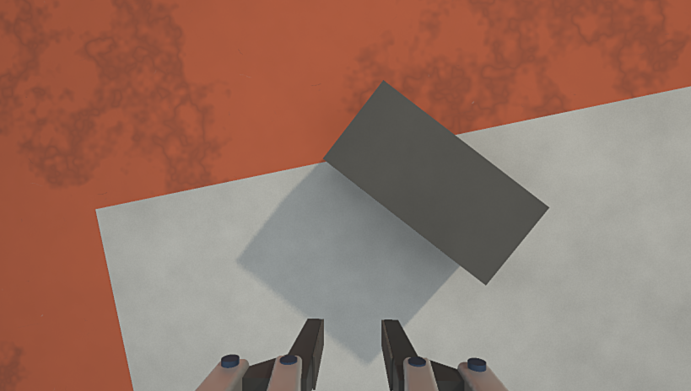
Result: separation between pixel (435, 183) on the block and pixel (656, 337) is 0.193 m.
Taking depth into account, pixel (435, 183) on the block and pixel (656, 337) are 0.193 m apart.
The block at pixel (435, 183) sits 0.198 m from the camera.
